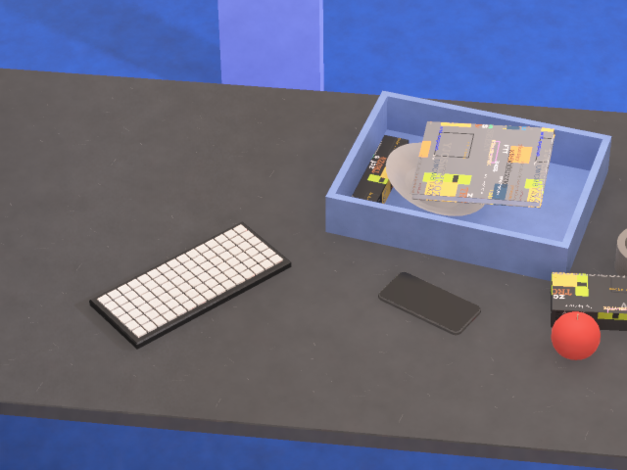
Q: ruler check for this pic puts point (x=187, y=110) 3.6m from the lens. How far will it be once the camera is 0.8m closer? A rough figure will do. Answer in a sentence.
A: It works out to 2.8m.
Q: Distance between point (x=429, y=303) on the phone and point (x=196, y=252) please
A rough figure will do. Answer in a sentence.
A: It comes to 0.4m.
